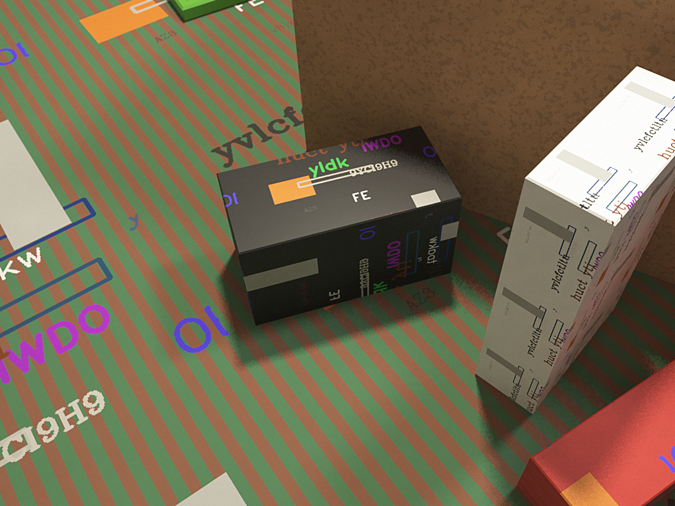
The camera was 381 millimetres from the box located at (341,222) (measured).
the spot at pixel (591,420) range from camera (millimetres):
340
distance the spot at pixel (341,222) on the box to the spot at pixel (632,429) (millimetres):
185
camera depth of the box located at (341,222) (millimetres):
381
